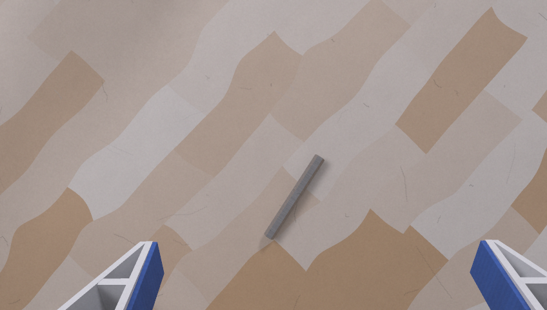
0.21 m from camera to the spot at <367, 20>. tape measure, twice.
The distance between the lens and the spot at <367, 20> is 0.21 m.
